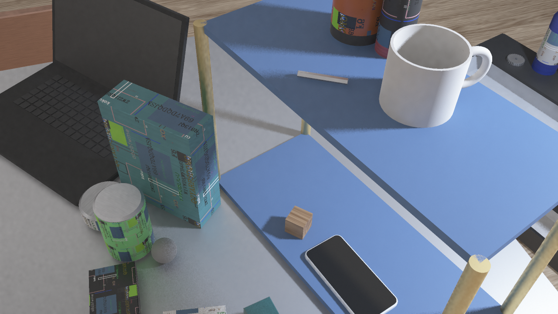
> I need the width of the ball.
Something like 0.038 m.
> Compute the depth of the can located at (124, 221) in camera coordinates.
0.759 m or so.
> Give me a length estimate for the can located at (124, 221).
Estimated 0.125 m.
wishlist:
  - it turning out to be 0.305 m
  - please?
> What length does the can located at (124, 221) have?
0.125 m, roughly.
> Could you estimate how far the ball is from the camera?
Approximately 0.808 m.
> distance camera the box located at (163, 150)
0.783 m or so.
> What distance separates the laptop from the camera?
Roughly 1.132 m from the viewpoint.
